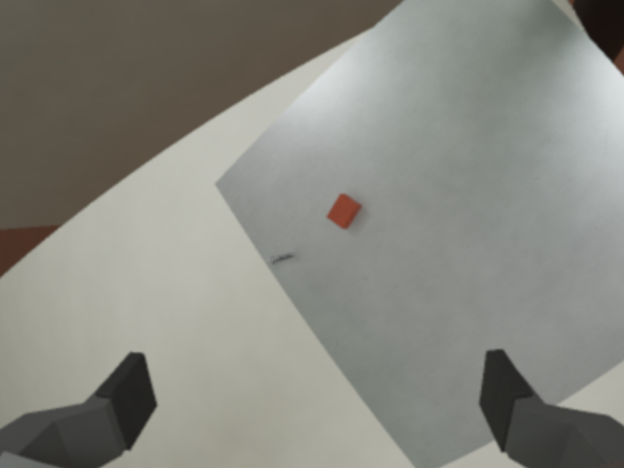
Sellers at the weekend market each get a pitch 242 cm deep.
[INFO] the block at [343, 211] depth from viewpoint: 39 cm.
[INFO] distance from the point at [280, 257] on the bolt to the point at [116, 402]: 34 cm.
